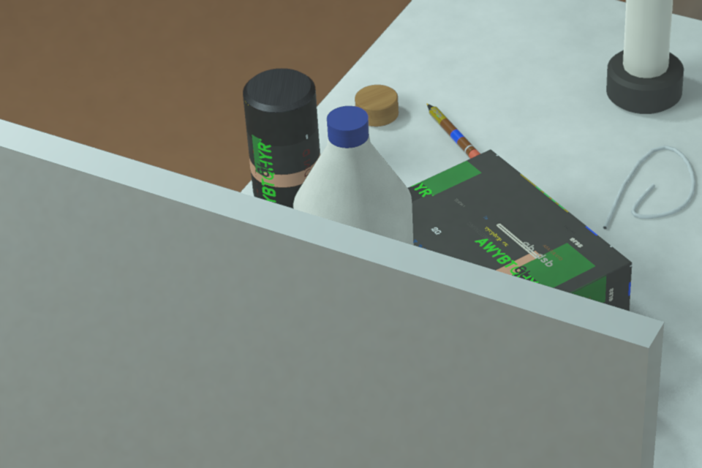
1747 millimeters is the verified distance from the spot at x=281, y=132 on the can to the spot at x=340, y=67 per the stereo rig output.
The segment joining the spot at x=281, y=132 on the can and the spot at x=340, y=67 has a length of 1747 millimeters.
